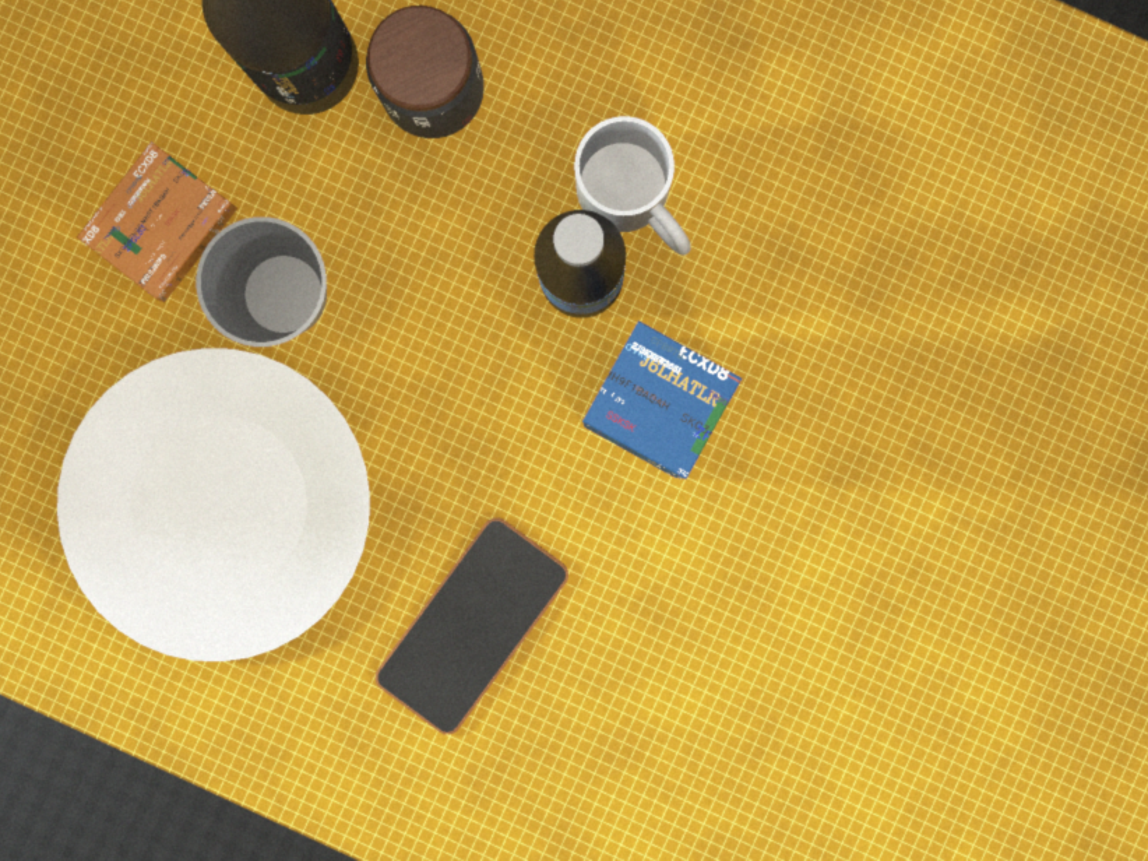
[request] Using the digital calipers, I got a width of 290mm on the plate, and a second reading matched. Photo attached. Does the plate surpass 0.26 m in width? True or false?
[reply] true
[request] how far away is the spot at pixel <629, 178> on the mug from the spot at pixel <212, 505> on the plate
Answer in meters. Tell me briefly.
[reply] It comes to 0.5 m.
